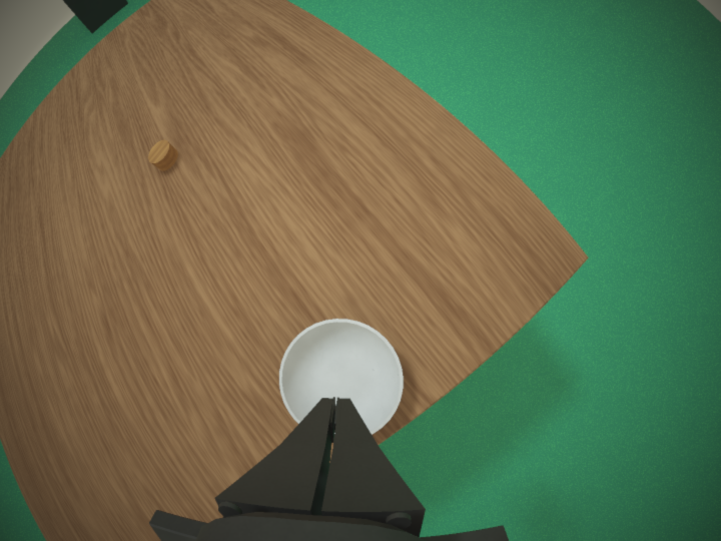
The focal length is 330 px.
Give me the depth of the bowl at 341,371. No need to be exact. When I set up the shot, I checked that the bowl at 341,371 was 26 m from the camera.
26 m can't be right. It looks like about 0.34 m.
